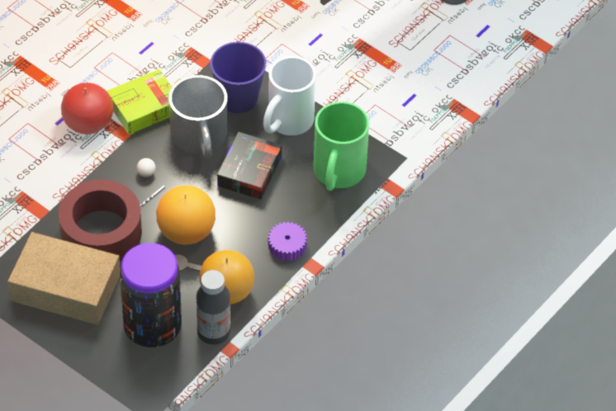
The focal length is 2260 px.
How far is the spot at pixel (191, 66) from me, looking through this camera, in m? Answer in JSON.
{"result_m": 3.35}
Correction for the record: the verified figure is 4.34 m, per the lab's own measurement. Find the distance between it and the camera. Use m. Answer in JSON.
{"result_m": 4.34}
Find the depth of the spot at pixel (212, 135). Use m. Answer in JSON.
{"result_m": 4.18}
